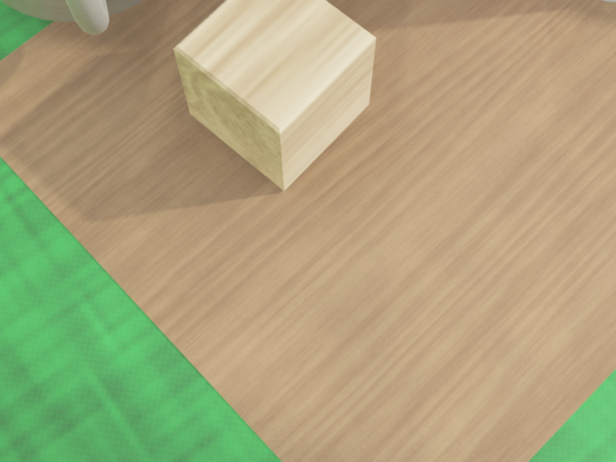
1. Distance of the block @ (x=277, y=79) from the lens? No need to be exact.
approx. 12 inches
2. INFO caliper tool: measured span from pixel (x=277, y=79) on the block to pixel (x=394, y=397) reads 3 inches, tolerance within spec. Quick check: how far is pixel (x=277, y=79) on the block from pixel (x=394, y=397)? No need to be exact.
3 inches
